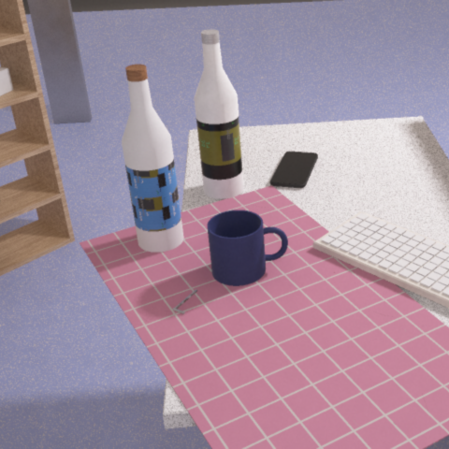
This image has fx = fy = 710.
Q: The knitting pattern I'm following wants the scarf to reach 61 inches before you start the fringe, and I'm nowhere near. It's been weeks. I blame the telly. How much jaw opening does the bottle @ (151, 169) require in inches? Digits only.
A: 2.9
